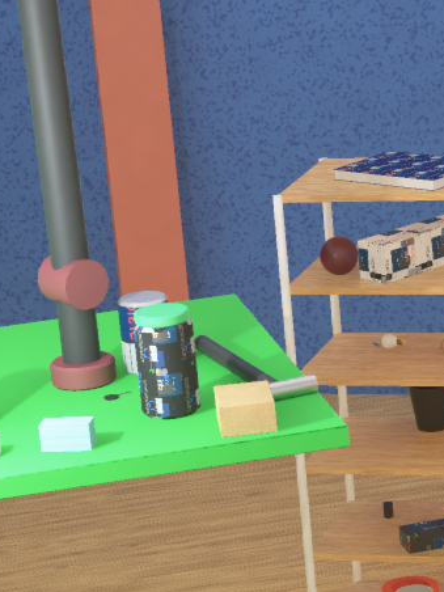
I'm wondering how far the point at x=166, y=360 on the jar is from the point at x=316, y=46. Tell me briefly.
My estimate is 2.81 m.
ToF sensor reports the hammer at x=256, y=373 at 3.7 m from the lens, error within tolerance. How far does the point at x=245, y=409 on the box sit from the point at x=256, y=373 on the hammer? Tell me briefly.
It comes to 0.21 m.
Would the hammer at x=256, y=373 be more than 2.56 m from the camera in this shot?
yes
